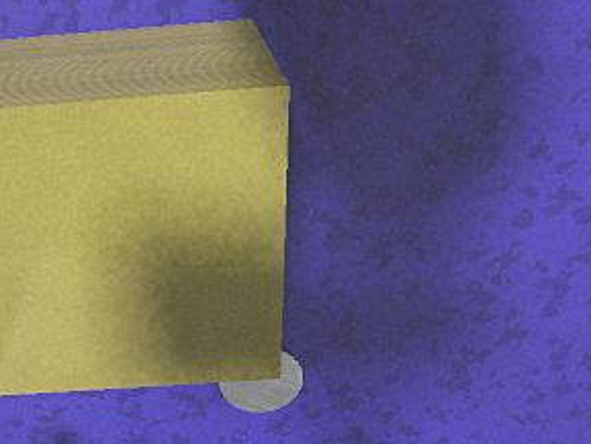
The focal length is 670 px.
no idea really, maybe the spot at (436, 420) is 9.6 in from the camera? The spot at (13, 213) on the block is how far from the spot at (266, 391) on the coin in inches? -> Around 4.3 in
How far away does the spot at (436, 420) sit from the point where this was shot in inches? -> Around 8.4 in
